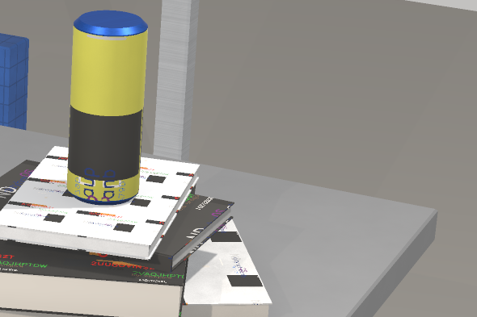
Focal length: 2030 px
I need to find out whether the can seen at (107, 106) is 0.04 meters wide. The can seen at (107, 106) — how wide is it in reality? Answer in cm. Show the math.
Distance ≈ 145.6 cm
Edge pixels: (70, 106), (142, 109)
Span in the image = √((142 − 70)² + (109 − 106)²) = 72 px
Physical span = distance × span in the image ÷ focal length = 145.6 × 72 ÷ 2030 = 5.2 cm
